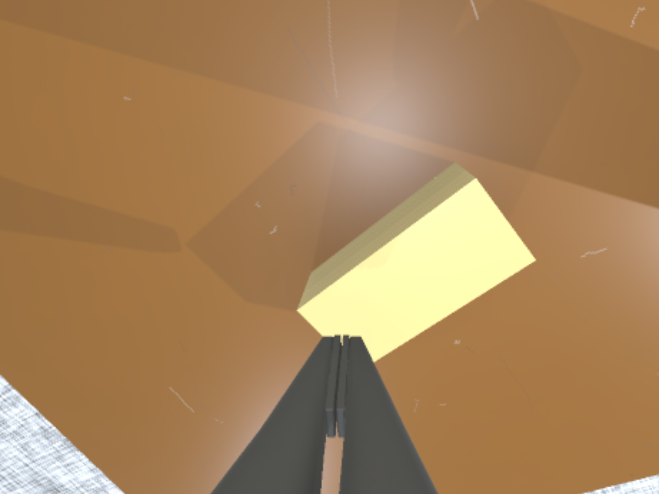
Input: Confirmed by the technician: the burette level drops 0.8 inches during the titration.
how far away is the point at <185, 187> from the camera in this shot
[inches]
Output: 6.8
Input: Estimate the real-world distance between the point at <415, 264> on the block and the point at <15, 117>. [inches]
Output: 7.5
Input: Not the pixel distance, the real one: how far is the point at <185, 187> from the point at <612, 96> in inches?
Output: 7.5
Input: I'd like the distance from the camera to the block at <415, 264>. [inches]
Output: 5.3
